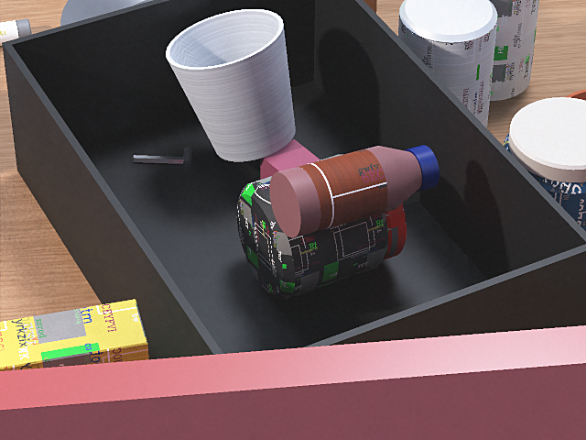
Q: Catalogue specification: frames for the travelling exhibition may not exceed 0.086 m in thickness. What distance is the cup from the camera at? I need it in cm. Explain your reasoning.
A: Actual size ≈ 7.7 cm
Endpoints: (193, 108), (286, 62)
Apparent size = √((286 − 193)² + (108 − 62)²) = 104 px
Focal length ≈ 1830 px
Depth = focal length × actual size / apparent size = 1830 × 7.7 / 104 = 135.5 cm
